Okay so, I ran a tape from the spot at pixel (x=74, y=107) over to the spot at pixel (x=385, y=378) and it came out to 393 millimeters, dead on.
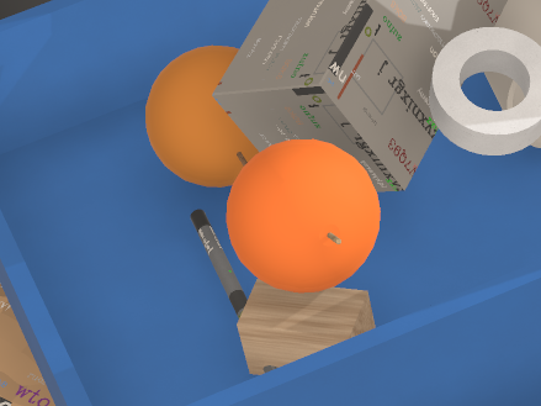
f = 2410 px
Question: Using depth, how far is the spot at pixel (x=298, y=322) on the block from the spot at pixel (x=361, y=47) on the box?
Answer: 165 millimeters

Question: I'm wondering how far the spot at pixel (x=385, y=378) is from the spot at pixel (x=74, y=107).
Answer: 393 millimeters

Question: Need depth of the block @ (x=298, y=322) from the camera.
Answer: 1394 millimeters

